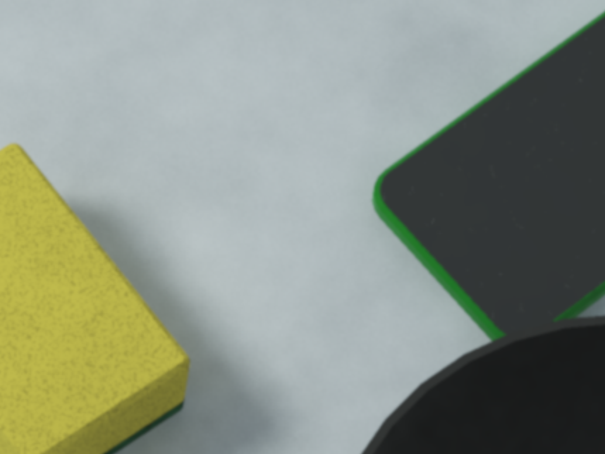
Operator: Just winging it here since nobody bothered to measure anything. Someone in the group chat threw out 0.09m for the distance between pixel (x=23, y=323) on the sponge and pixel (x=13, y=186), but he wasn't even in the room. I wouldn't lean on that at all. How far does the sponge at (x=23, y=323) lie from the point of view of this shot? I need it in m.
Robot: 1.31m
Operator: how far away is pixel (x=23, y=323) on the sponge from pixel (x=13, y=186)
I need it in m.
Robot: 0.05m
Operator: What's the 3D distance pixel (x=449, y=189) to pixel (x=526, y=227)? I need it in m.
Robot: 0.03m
